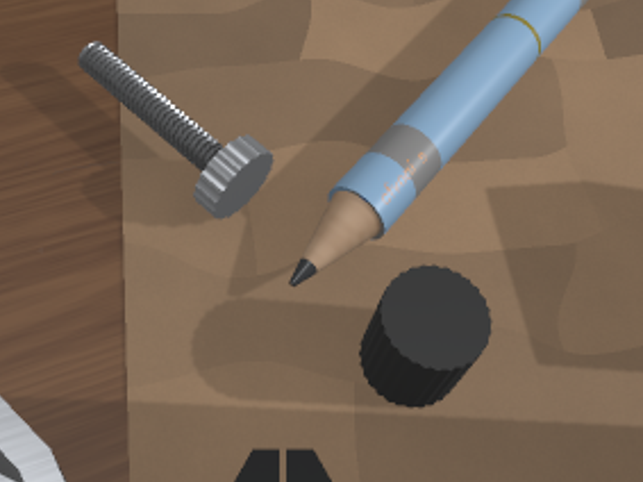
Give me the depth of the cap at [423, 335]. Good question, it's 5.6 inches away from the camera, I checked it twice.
5.6 inches
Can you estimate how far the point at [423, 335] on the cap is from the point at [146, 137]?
2.9 inches
